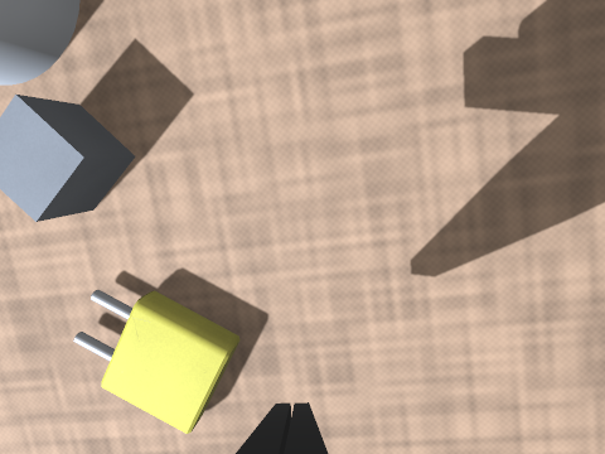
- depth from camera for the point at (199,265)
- 0.157 meters
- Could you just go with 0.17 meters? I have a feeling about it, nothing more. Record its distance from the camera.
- 0.157 meters
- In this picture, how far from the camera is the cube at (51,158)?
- 0.13 meters
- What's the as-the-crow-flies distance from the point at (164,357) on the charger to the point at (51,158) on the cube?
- 0.074 meters
